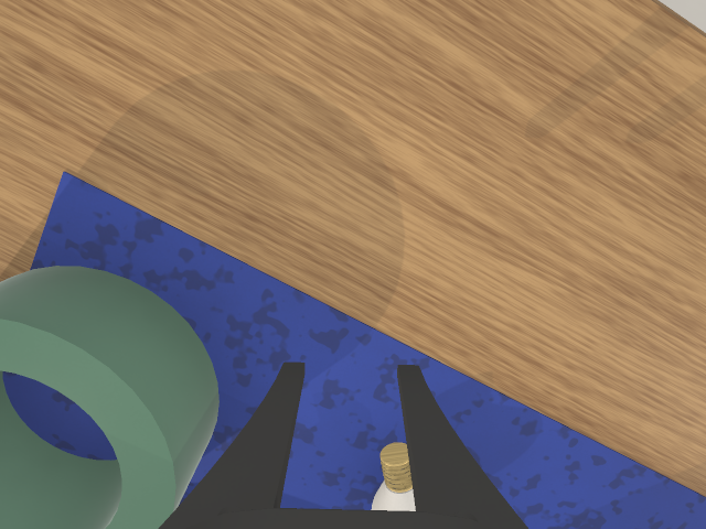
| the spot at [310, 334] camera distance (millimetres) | 189 |
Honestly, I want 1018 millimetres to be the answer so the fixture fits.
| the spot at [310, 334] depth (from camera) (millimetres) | 189 |
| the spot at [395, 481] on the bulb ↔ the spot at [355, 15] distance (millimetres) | 174 |
